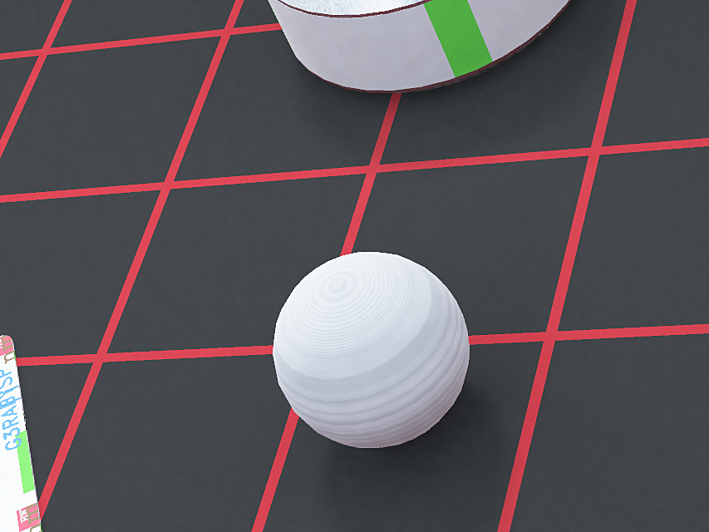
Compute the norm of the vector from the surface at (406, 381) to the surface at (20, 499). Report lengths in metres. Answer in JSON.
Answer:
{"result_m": 0.109}
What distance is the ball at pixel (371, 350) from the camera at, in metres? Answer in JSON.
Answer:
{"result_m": 0.511}
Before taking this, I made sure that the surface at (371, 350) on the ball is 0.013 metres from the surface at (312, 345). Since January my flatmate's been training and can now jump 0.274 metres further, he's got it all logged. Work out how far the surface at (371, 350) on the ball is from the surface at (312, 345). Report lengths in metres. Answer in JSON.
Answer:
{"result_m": 0.013}
